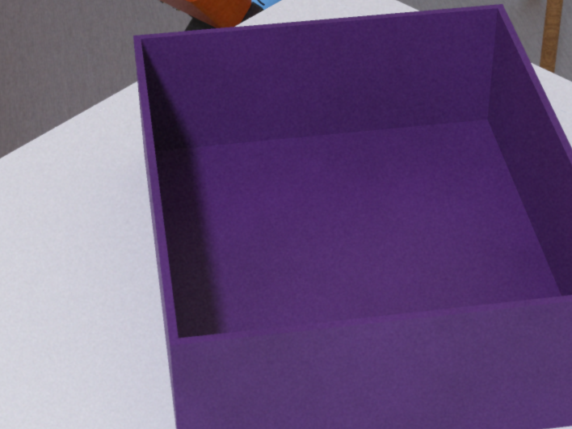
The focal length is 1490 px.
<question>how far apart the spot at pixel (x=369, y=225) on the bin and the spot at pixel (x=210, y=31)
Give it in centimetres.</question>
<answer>They're about 8.6 centimetres apart.</answer>
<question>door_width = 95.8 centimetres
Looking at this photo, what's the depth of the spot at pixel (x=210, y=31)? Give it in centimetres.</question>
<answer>Roughly 51.4 centimetres.</answer>
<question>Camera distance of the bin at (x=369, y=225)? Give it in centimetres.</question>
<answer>Estimated at 50.8 centimetres.</answer>
